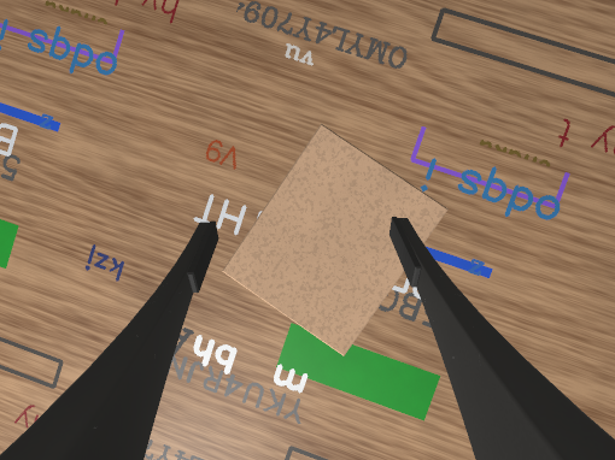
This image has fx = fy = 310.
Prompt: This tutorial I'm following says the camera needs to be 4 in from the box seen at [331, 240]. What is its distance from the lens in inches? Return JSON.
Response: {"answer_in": 6.8}

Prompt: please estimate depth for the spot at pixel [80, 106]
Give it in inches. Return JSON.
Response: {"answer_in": 10.2}

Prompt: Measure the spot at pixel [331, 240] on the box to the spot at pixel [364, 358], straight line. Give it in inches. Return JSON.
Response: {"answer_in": 5.6}

